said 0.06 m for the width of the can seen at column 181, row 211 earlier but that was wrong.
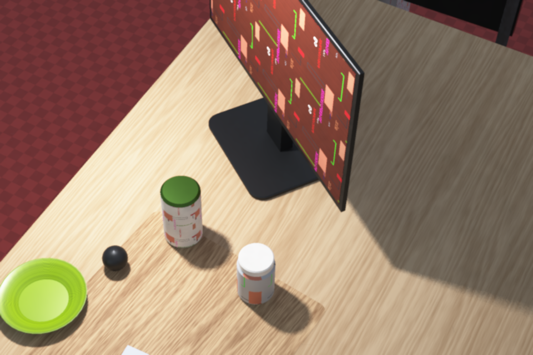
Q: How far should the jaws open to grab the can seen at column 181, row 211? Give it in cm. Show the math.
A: Depth ≈ 161.0 cm
Endpoints: (162, 212), (201, 210)
Apparent size = √((201 − 162)² + (212 − 210)²) = 39 px
Focal length ≈ 990 px
Real size = depth × apparent size / focal length = 161.0 × 39 / 990 = 6.3 cm
